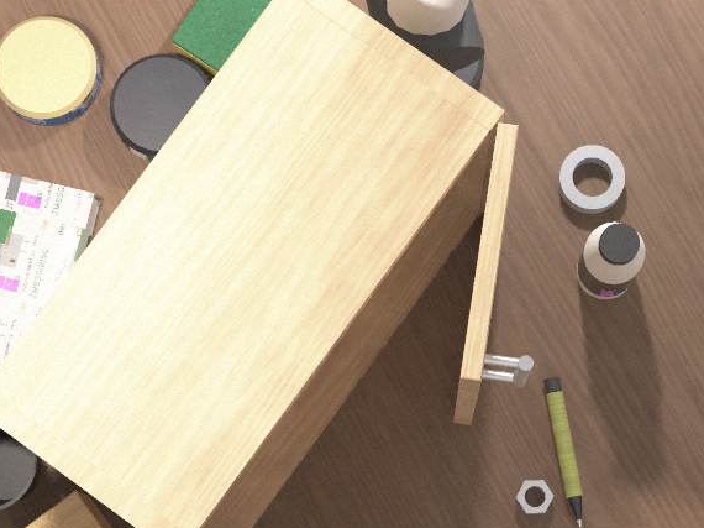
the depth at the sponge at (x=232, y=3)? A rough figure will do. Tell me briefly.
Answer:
Approximately 1.7 metres.
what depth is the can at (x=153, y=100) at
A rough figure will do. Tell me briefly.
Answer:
The camera is 1.7 metres from the can at (x=153, y=100).
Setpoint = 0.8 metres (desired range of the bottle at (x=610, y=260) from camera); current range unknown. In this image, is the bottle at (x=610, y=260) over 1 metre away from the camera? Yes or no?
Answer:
yes
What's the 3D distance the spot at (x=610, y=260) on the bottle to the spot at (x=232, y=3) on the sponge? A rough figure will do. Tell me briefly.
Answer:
My estimate is 0.4 metres.
